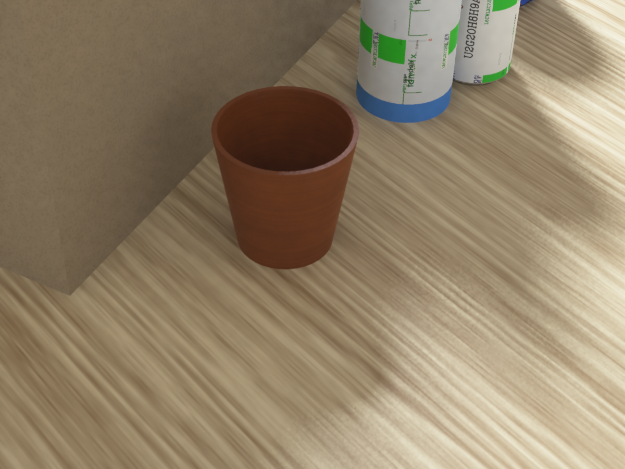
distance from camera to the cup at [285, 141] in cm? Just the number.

68.9

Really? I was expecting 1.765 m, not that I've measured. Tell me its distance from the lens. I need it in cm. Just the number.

68.9

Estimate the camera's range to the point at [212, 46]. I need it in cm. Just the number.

71.1

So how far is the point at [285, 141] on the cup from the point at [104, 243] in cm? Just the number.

12

